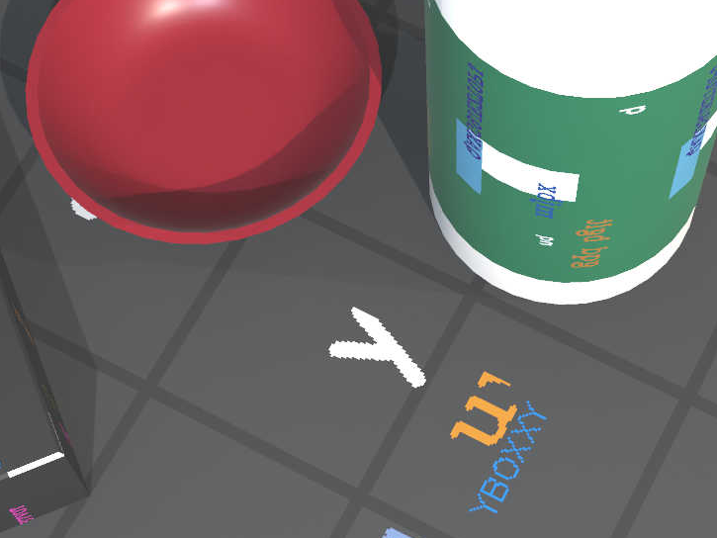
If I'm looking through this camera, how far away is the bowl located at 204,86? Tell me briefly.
I'd estimate 50.6 centimetres.
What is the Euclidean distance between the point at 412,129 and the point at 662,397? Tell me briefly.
approx 9.6 centimetres
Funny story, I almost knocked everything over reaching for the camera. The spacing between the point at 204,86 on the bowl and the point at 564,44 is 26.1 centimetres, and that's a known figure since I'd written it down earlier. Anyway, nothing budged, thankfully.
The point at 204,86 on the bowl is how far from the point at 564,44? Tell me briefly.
It comes to 26.1 centimetres.
